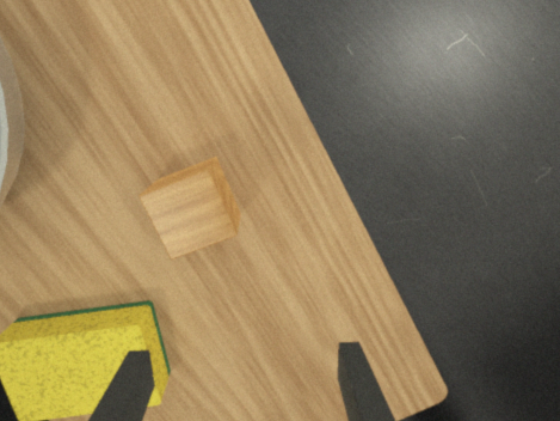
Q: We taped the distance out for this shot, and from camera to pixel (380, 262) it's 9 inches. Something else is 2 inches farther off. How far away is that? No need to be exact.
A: 11 inches
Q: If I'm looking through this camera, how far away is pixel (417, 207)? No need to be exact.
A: 9 inches
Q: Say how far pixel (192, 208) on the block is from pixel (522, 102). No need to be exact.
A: 7 inches
